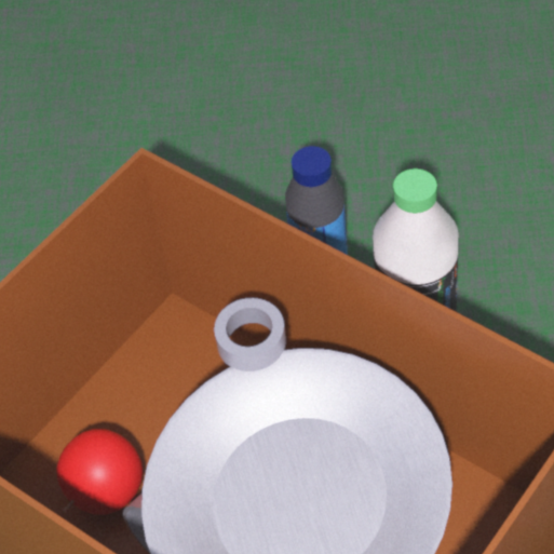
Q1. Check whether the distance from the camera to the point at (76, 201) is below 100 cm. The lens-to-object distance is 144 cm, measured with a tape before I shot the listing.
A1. nope

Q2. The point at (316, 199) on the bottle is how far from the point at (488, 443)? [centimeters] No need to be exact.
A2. 25 cm

